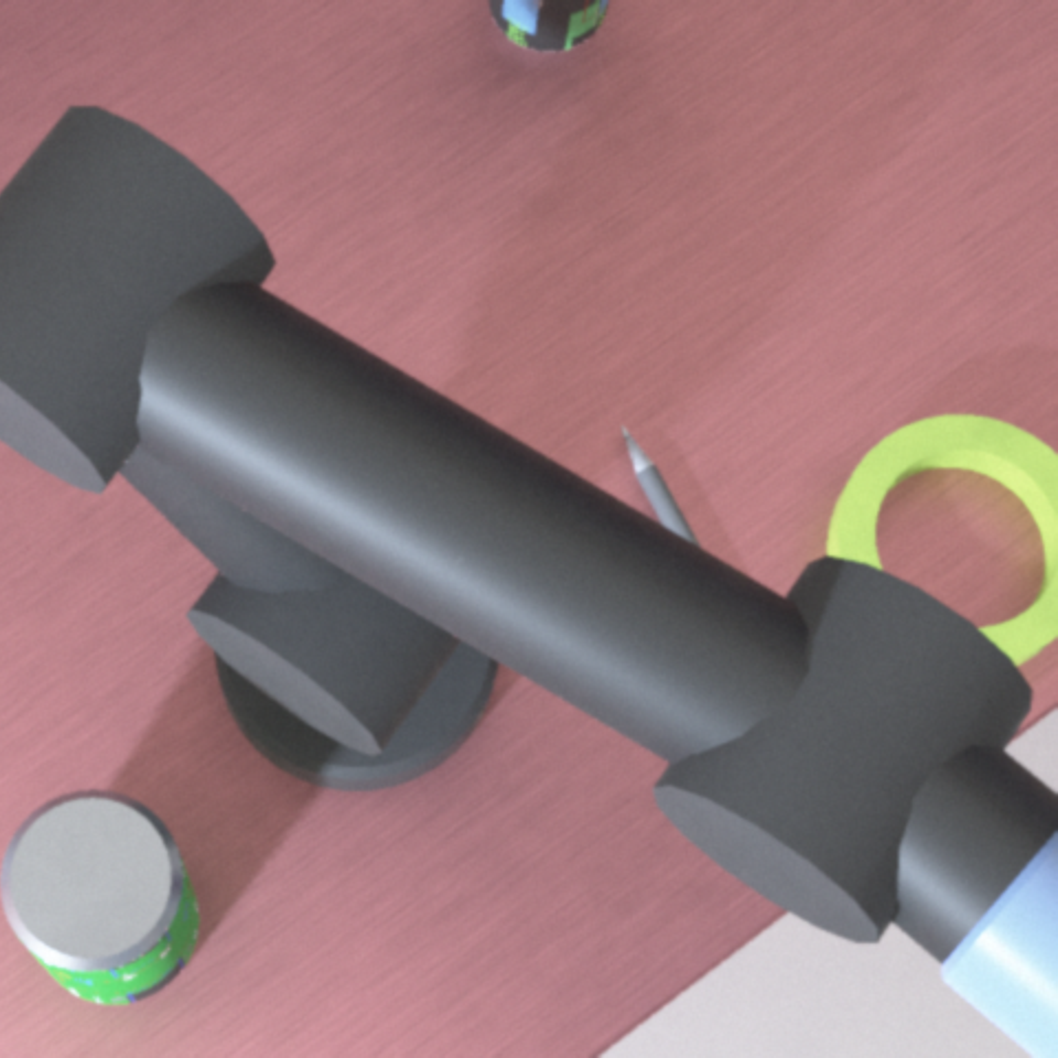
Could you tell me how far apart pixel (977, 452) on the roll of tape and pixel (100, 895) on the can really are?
16.3 in
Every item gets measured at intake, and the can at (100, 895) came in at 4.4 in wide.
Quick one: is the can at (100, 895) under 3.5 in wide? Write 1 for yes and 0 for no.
0
